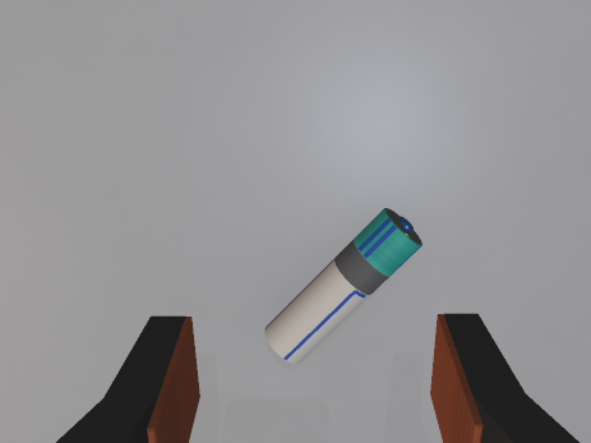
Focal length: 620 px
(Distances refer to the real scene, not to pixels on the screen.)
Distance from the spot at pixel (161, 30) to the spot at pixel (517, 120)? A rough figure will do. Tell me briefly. It comes to 0.09 meters.
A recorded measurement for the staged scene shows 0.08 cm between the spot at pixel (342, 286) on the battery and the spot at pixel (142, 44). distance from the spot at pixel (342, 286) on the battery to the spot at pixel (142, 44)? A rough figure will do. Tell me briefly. 0.08 cm can't be right. It looks like about 0.08 meters.
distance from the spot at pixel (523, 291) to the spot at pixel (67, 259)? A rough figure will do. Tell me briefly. Estimated: 0.13 meters.
